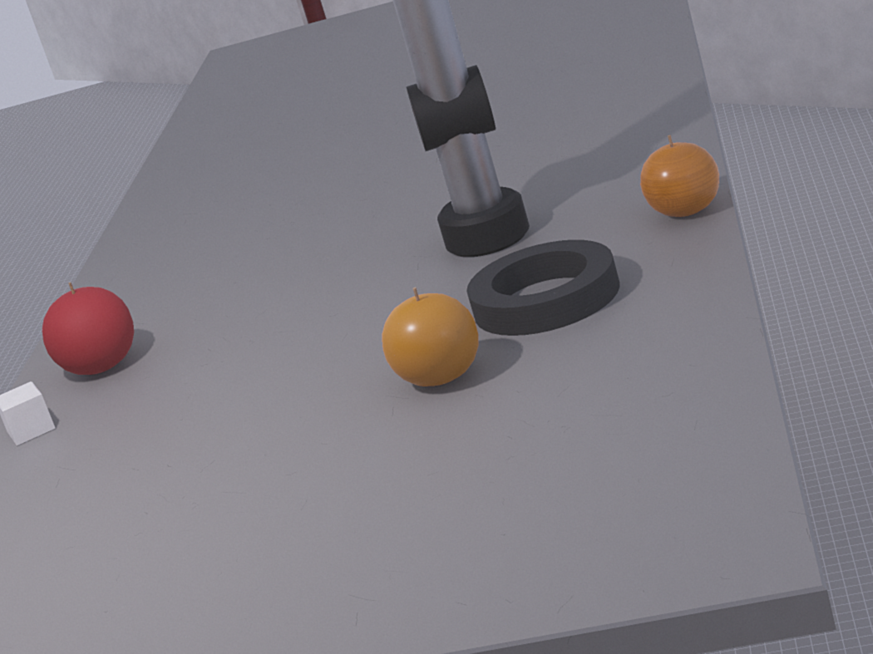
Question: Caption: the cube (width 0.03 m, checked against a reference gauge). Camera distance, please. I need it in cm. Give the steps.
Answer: True size ≈ 3.0 cm (from the question)
Endpoints: (3, 422), (45, 404)
Apparent size = √((45 − 3)² + (422 − 404)²) = 46 px
Focal length ≈ 1830 px
Distance = focal length × true size ÷ apparent size = 1830 × 3.0 ÷ 46 = 119.3 cm
